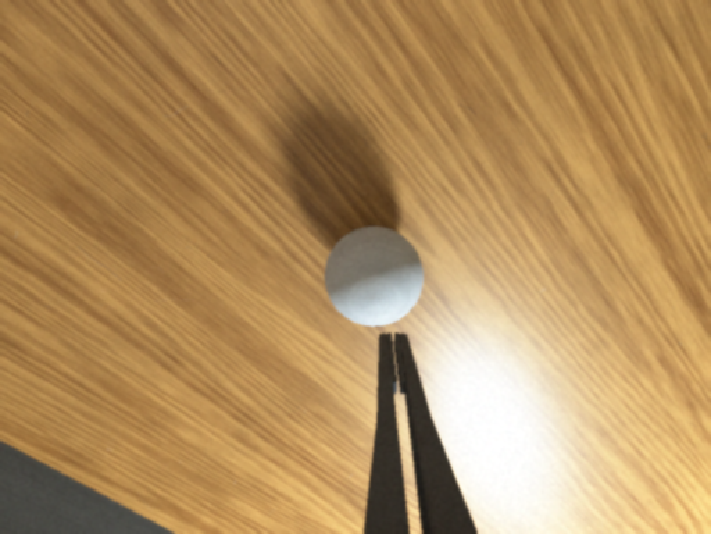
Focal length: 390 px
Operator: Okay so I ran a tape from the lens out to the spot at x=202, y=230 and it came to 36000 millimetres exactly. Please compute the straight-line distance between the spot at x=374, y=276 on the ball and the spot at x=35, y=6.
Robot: 212 millimetres.
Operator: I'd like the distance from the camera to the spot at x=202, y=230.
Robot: Roughly 247 millimetres. The 36000 millimetres figure must have the wrong number or unit.
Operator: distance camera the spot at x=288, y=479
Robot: 363 millimetres.
